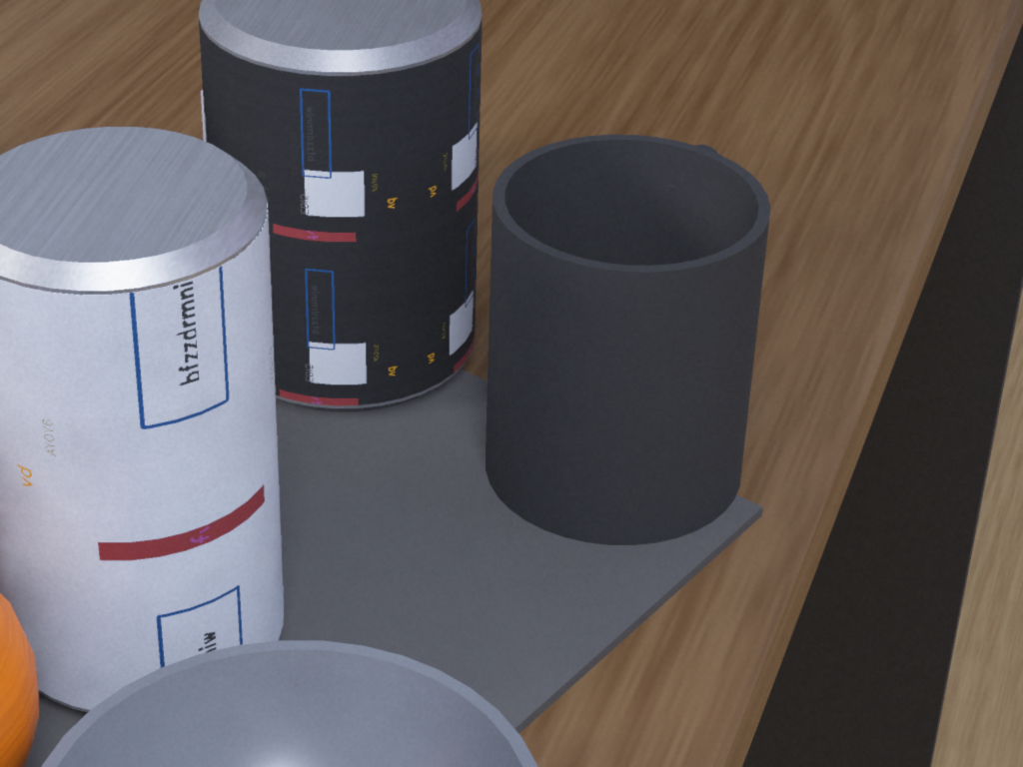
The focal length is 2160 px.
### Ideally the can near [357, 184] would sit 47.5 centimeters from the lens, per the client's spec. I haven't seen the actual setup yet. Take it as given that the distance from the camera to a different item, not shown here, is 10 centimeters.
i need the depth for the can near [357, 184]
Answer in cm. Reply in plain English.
The range from the camera to the can near [357, 184] is 55.5 centimeters.

